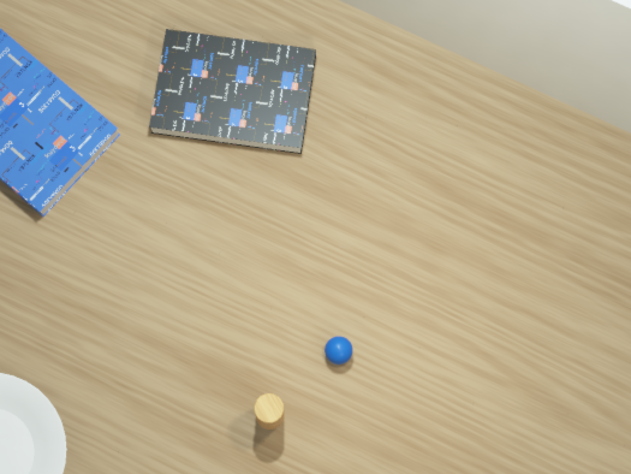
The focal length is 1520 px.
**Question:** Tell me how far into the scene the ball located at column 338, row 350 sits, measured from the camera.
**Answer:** roughly 2.12 meters

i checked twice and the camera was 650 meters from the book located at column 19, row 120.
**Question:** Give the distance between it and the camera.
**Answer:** About 2.2 meters, going by the photo. Is 650 meters a typo?

